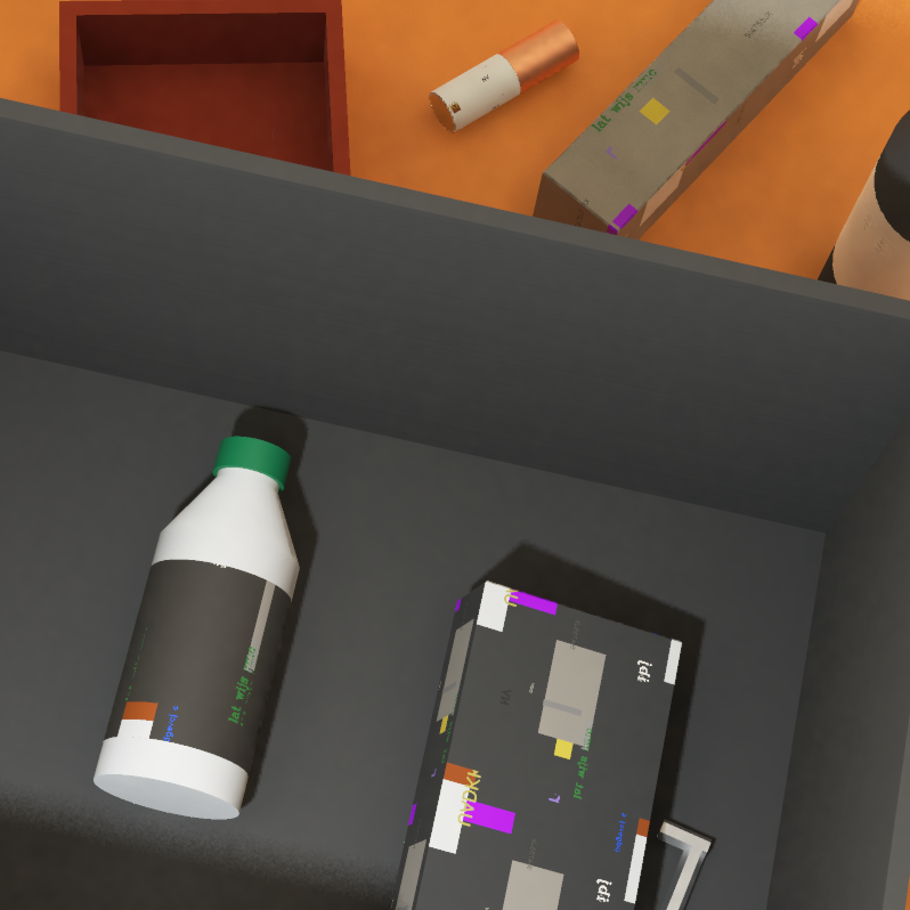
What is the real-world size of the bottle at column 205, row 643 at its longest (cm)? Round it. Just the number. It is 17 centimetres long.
17
